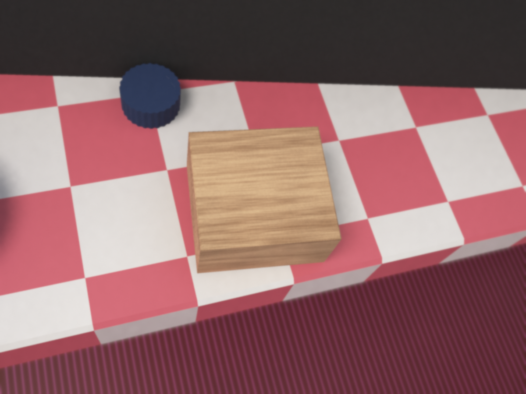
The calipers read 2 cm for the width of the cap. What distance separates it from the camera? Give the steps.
Physical size = 2.0 cm, as given
Edge pixels: (120, 96), (180, 96)
Size in the image = 180 - 120 = 60 px
Focal length ≈ 580 px
Distance from the camera = focal length · physical size / size in the image = 580 · 2.0 / 60 = 19.3 cm
